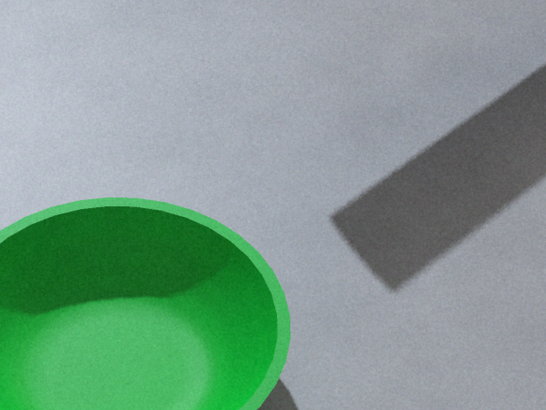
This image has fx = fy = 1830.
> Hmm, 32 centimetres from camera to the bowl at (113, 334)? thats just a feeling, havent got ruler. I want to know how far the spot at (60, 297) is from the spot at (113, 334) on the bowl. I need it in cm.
About 1.7 cm
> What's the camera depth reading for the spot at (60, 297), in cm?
About 44.5 cm
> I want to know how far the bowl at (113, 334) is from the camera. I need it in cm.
About 43.9 cm
